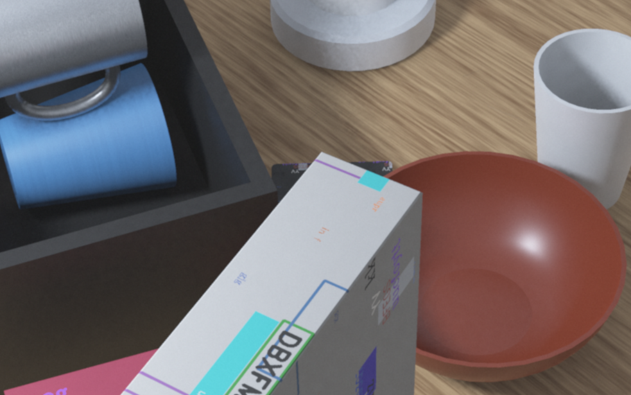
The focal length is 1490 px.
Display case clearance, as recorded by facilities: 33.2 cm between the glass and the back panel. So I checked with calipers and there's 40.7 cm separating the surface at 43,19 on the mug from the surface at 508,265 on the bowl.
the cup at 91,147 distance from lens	116.8 cm.
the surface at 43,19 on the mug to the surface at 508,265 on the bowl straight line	40.7 cm.
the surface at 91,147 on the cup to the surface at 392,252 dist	45.8 cm.
